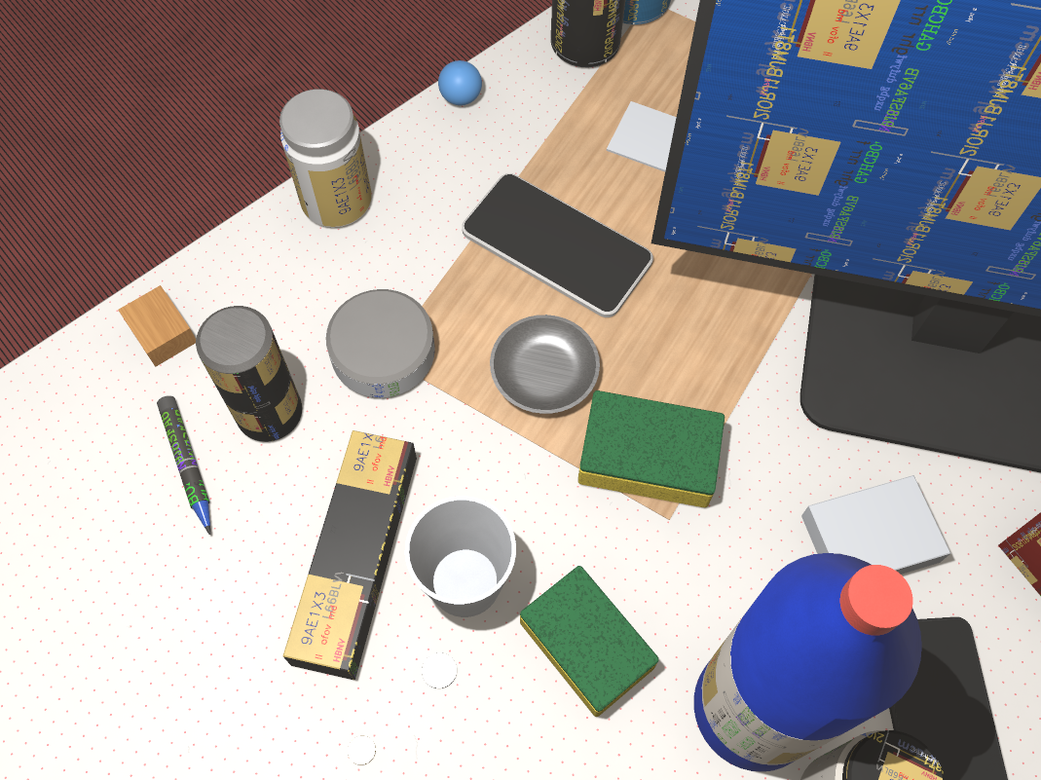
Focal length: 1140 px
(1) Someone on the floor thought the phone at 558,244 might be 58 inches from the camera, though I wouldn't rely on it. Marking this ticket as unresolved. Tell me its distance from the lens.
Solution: Maybe 38.3 inches.
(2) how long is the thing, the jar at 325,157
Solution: I'd say 4.8 inches.
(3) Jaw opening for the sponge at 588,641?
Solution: I'd say 2.4 inches.
